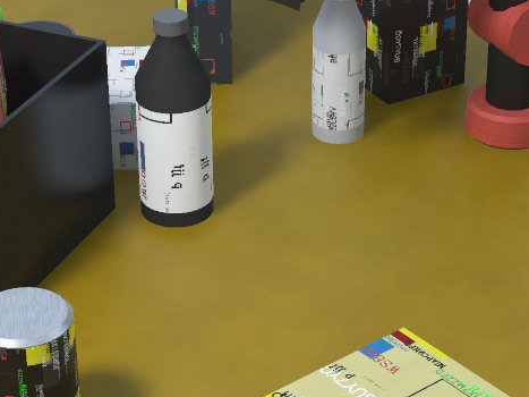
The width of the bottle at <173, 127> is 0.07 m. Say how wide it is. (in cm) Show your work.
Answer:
True size = 7.0 cm (from the question)
So the width is 7.0 cm.
